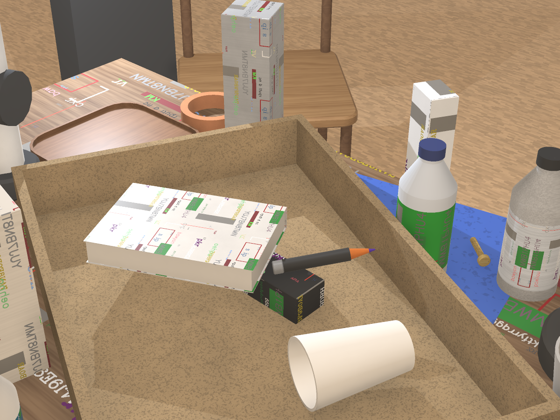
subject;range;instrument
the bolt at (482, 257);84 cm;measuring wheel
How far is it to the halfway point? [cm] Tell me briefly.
That would be 42 cm.
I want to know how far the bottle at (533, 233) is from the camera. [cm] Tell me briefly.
76.3 cm from the camera.
